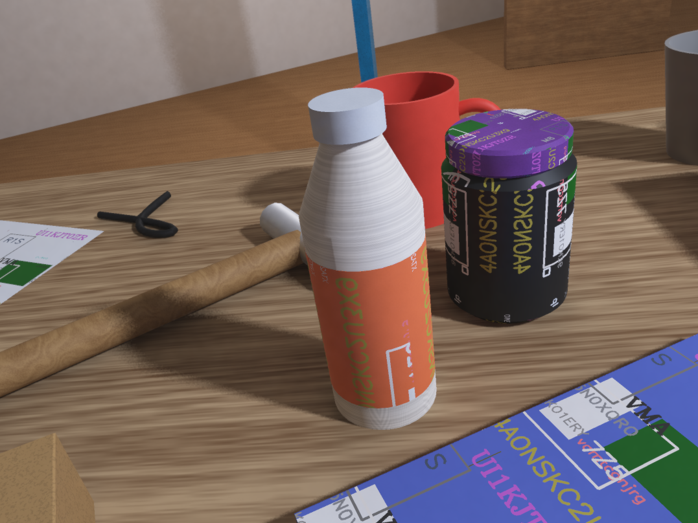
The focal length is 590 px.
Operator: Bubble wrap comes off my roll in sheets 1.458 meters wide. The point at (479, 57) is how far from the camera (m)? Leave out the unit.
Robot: 3.495
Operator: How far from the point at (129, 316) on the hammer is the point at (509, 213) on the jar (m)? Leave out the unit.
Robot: 0.237
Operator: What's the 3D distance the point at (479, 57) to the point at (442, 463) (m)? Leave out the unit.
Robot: 3.574
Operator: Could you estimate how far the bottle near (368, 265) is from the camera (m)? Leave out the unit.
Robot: 0.24
